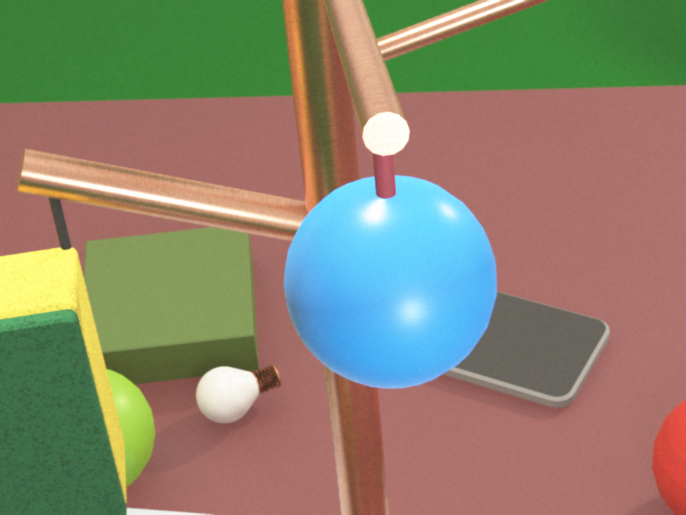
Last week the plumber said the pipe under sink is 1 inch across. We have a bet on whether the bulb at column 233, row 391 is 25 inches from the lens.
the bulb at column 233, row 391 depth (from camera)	34 inches.
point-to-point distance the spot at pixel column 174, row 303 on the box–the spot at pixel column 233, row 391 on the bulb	3 inches.
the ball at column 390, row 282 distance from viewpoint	11 inches.
